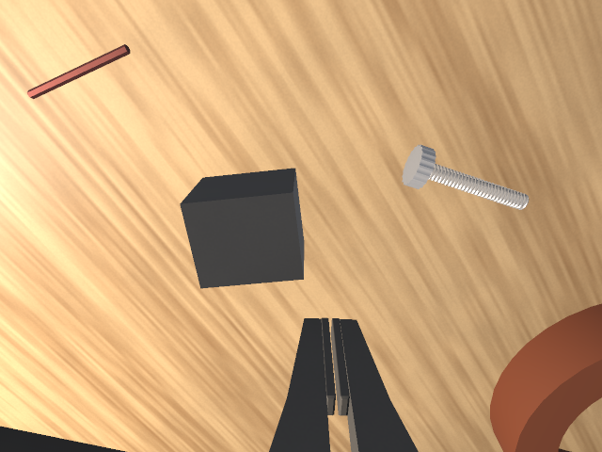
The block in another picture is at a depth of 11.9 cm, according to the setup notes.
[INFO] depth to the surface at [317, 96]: 13.2 cm
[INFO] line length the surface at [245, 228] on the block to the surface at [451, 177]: 7.1 cm
